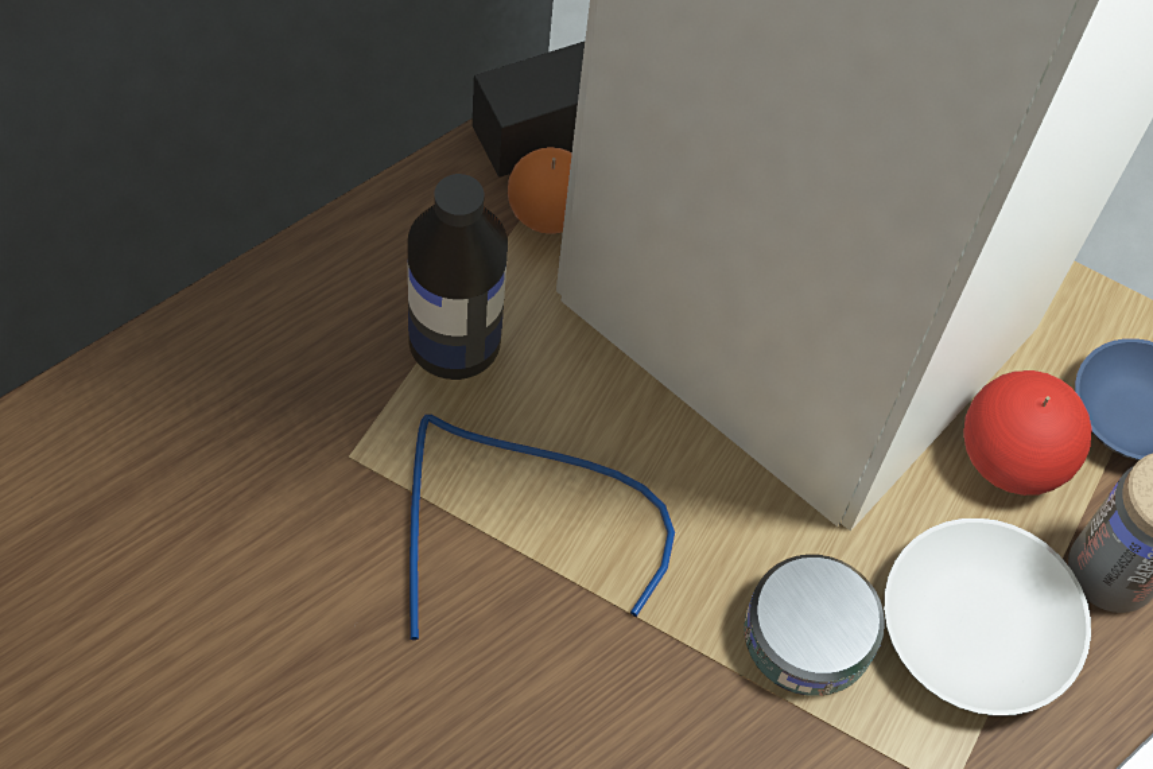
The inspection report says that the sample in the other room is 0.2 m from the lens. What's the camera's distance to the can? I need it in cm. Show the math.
Real size ≈ 8.3 cm
Endpoints: (753, 595), (873, 655)
Apparent size = sqrt((873 - 753)^2 + (655 - 595)^2) = 134 px
Focal length ≈ 1910 px
Depth = focal length * real size / apparent size = 1910 * 8.3 / 134 = 118.3 cm
